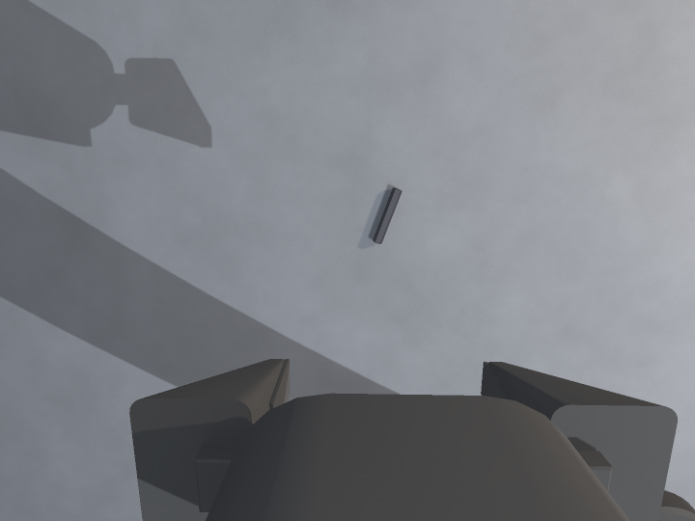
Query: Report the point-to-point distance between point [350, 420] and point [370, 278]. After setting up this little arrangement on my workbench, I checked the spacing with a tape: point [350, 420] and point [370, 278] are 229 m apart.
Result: About 229 mm, going by the photo. Is 229 m a typo?
